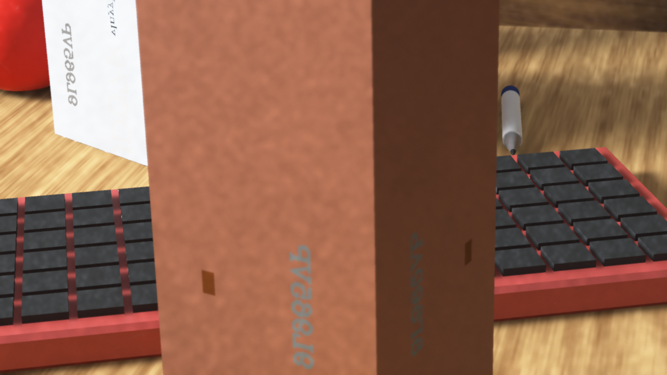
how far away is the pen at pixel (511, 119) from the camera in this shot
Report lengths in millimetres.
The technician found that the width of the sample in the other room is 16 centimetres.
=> 721 millimeters
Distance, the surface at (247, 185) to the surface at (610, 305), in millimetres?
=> 212 millimeters
